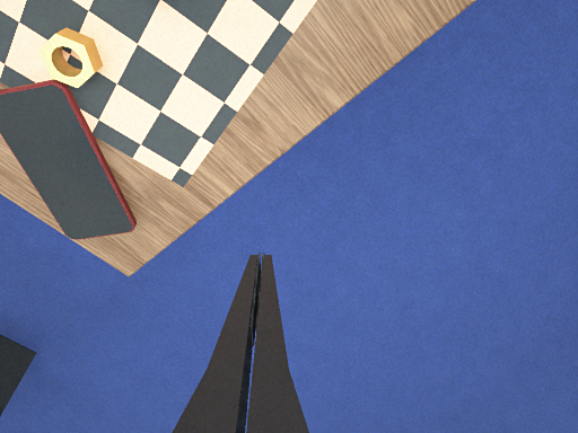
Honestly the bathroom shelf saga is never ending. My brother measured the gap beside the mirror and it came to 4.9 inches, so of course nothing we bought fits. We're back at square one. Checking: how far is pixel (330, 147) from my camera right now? 48.5 inches
